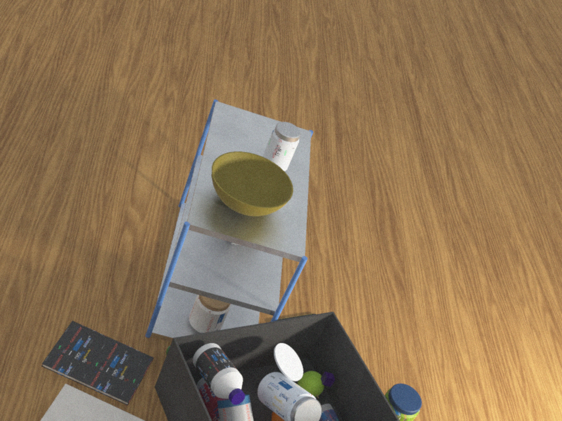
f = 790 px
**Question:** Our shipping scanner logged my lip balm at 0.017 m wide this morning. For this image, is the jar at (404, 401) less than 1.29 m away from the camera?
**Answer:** No

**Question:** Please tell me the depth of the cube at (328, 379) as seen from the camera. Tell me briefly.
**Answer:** Relative to the camera, the cube at (328, 379) sits at a depth of 1.76 m.

